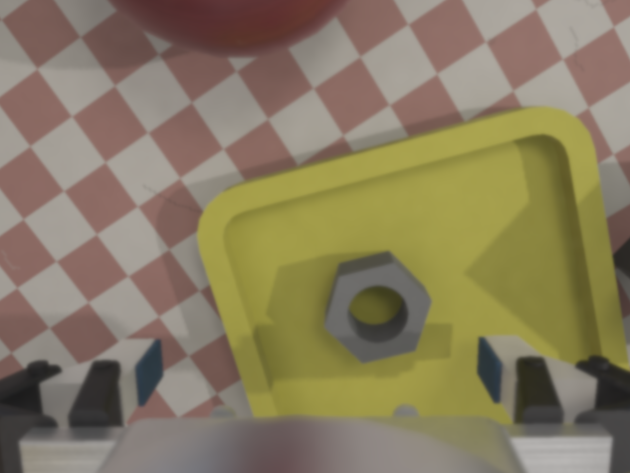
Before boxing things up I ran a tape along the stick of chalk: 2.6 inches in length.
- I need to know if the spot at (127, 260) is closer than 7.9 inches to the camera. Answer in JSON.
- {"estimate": true}
